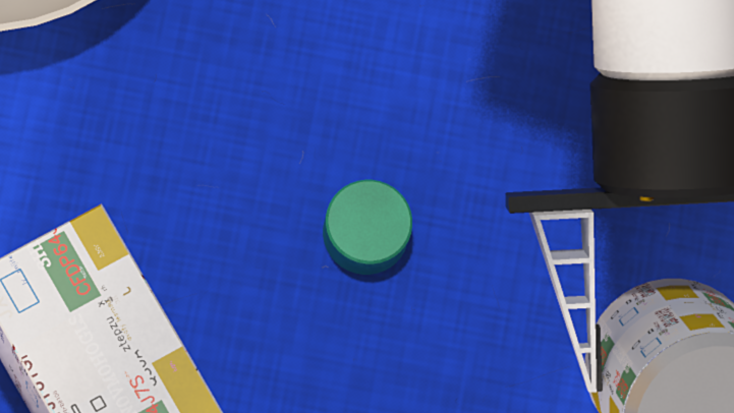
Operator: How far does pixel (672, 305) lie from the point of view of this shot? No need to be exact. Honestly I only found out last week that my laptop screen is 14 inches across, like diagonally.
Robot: 48 inches
